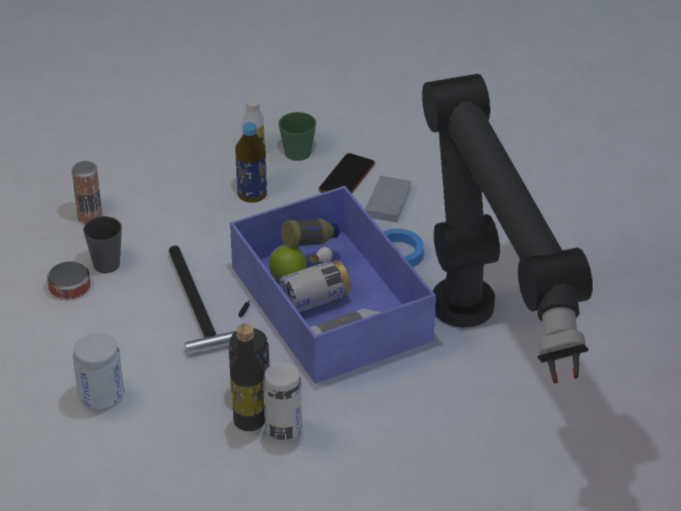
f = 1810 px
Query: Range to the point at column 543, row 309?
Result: about 3.13 metres
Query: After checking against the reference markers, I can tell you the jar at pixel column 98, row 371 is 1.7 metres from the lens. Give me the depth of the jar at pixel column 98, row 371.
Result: 1.7 metres
